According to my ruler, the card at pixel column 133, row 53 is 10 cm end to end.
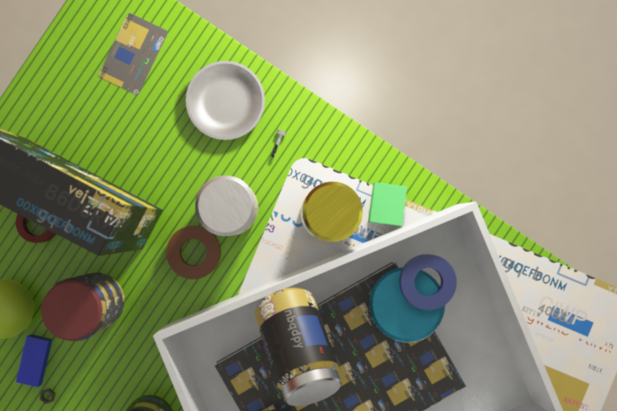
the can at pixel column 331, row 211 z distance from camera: 124 cm
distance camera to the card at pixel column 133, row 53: 139 cm
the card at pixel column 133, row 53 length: 10 cm
